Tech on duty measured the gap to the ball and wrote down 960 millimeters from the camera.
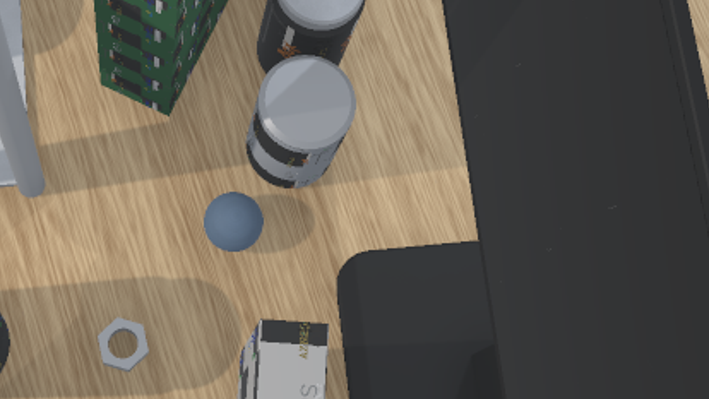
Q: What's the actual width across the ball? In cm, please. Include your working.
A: Distance from the camera ≈ 96.0 cm (given)
Opposite edges: (204, 221), (262, 221)
Apparent size = 262 − 204 = 58 px
Focal length ≈ 1380 px
True size = distance from the camera × apparent size ÷ focal length = 96.0 × 58 ÷ 1380 = 4.0 cm
